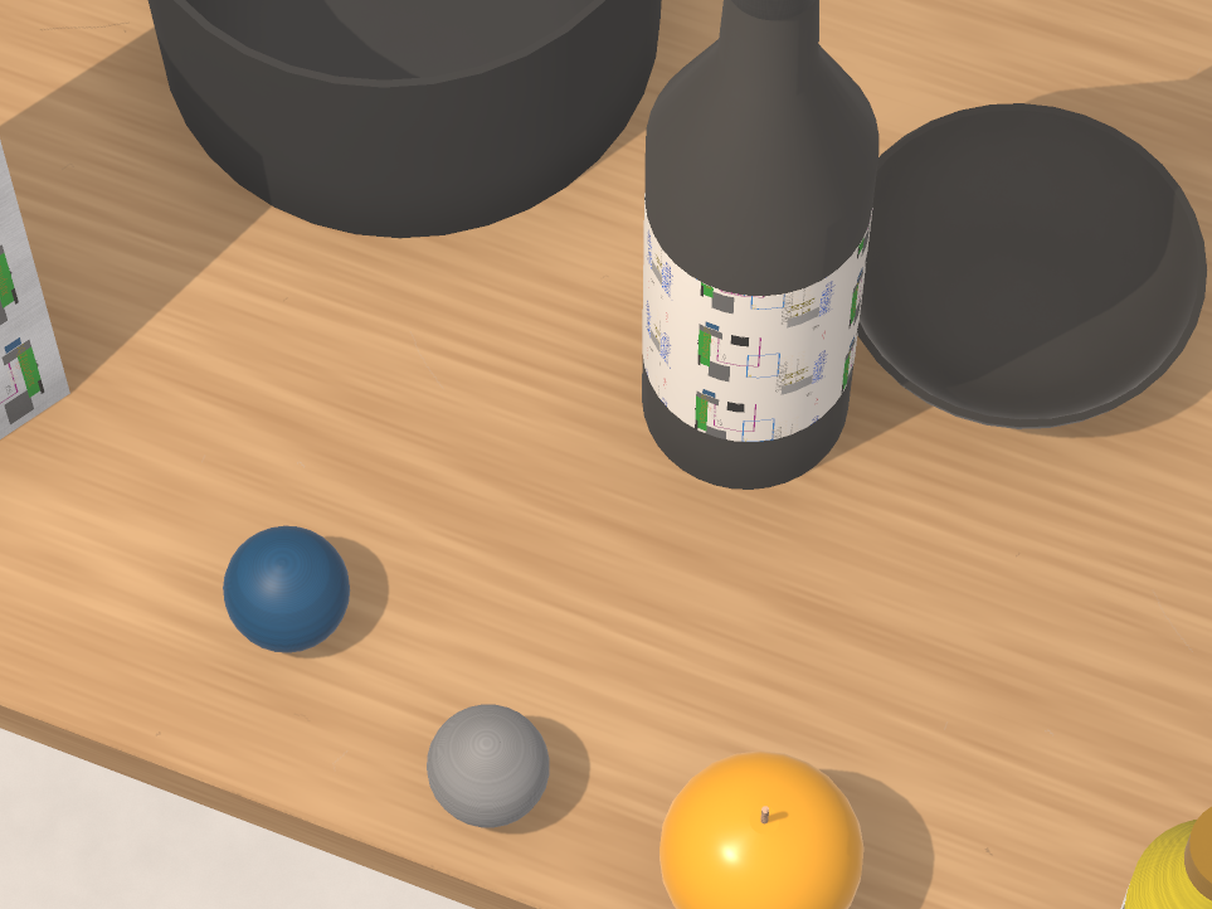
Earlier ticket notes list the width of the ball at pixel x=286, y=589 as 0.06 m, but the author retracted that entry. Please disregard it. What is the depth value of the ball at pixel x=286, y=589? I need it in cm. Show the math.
True size ≈ 4.4 cm
Edges: (223, 589), (349, 589)
Size in the image = 349 - 223 = 126 px
Focal length ≈ 3970 px
Depth = focal length · true size / size in the image = 3970 · 4.4 / 126 = 138.6 cm
